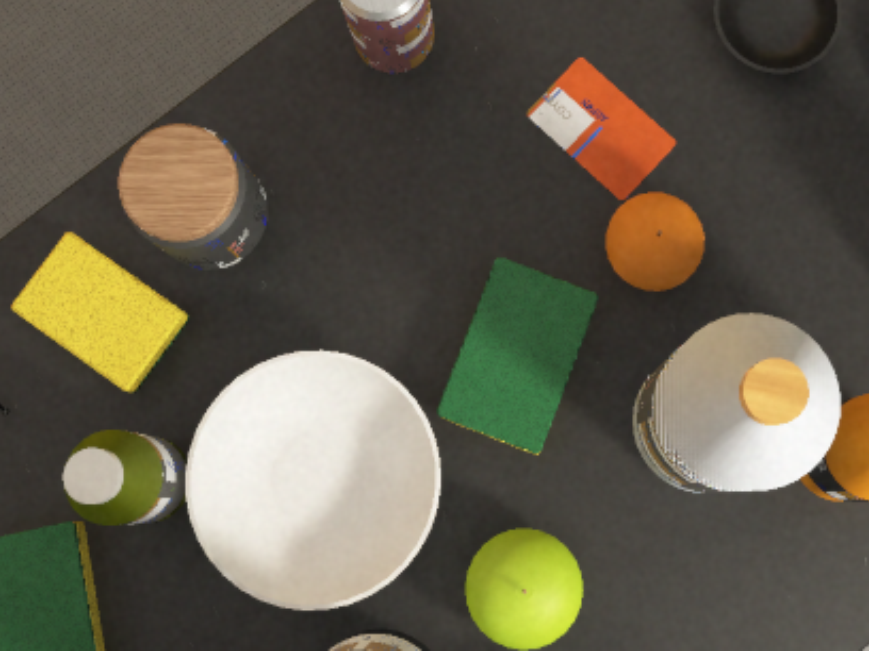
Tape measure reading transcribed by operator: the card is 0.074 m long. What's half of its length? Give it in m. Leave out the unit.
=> 0.037
